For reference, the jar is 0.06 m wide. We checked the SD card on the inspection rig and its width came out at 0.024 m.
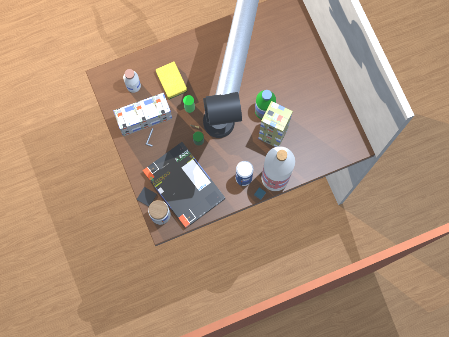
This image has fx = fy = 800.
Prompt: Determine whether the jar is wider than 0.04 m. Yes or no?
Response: yes

